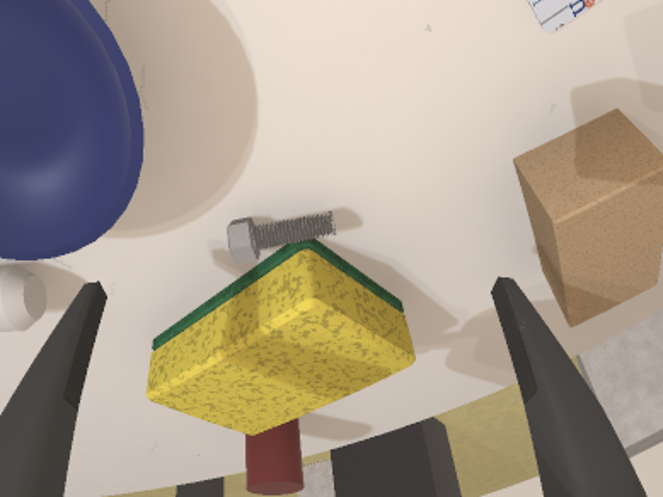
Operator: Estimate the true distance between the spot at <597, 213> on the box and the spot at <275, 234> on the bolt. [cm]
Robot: 9.4 cm
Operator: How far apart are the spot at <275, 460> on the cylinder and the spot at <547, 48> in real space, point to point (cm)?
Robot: 21.7 cm
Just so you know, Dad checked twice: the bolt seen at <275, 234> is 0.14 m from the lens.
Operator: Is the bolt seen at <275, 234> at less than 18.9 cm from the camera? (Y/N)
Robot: Y
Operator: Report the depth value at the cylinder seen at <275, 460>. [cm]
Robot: 22.4 cm
